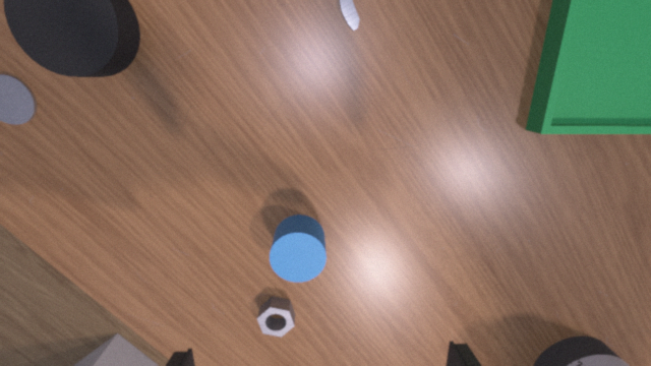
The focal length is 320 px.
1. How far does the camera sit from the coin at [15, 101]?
about 14.8 cm
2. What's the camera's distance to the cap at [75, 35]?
about 12.6 cm
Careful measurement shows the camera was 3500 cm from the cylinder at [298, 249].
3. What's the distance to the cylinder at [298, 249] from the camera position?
That 3500 cm doesn't fit this picture. I'd estimate 15.6 cm.
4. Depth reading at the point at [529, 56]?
about 15.2 cm
